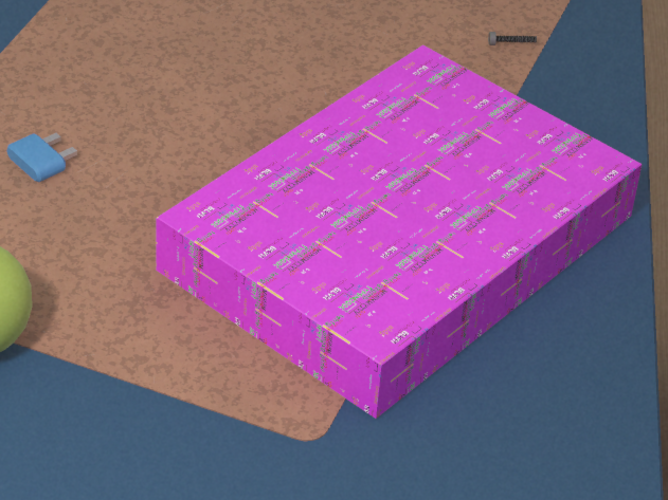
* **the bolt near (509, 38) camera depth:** 5.6 ft
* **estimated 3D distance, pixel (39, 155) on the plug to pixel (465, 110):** 1.1 ft
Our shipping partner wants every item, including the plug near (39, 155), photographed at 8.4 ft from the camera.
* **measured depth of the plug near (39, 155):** 5 ft
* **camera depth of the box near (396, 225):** 4.7 ft
